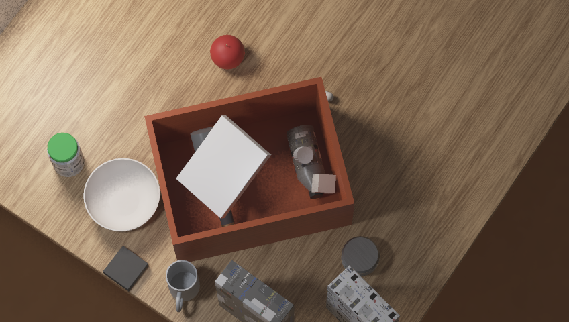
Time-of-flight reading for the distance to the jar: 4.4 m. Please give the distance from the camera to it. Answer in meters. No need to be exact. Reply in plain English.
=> 4.4 m, going by the figure you gave.
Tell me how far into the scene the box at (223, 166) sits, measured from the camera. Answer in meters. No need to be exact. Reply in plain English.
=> That's 4.3 m.
